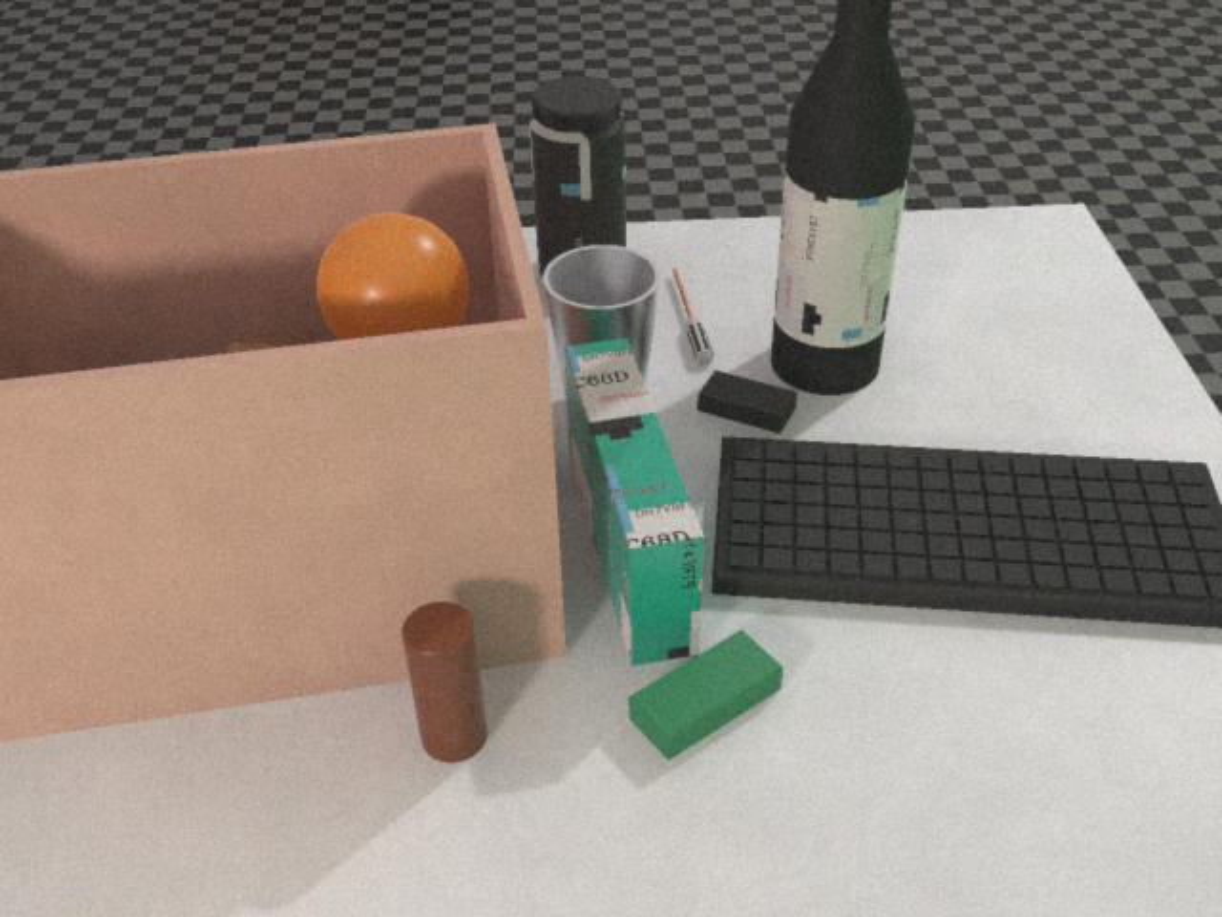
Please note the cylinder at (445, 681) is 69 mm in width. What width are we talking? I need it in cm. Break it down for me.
True span = 6.9 cm (given)
So the width is 6.9 cm.
